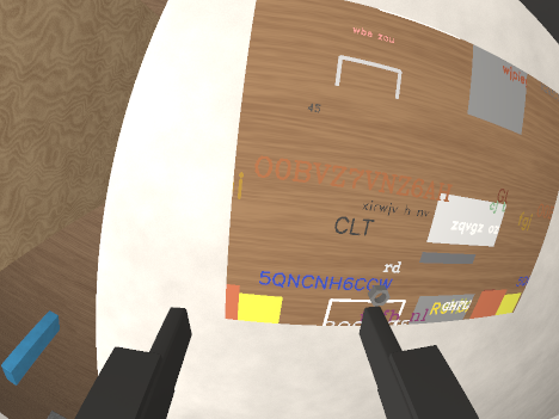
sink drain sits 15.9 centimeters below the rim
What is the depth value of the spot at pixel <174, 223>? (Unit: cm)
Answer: 16.4 centimeters
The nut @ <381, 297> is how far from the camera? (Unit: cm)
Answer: 18.2 centimeters
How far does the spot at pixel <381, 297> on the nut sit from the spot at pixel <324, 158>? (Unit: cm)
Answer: 10.4 centimeters
